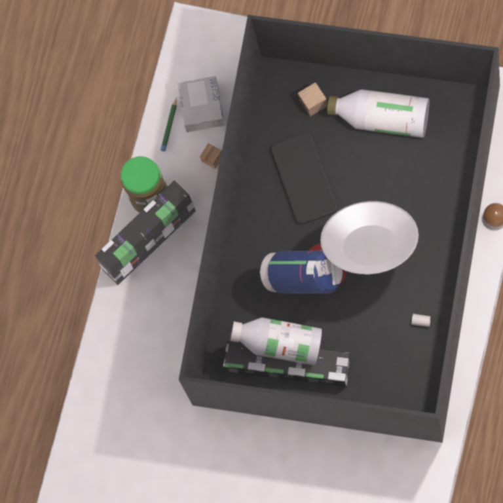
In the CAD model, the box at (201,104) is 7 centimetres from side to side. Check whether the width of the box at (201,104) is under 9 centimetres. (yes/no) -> Yes
